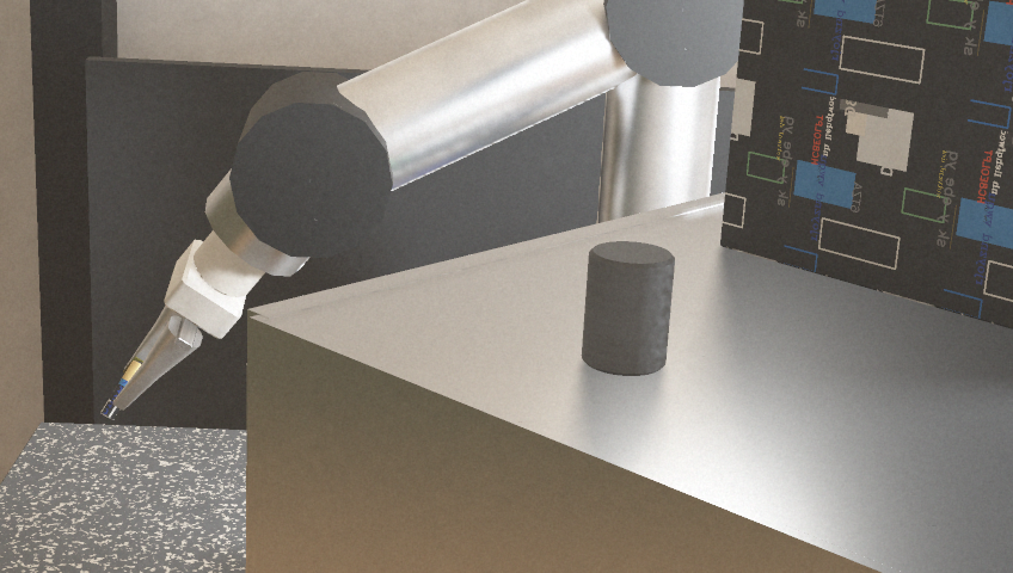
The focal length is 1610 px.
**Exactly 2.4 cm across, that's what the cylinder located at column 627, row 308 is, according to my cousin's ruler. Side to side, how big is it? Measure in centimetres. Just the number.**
2.4

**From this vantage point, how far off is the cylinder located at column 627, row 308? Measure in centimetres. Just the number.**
45.8

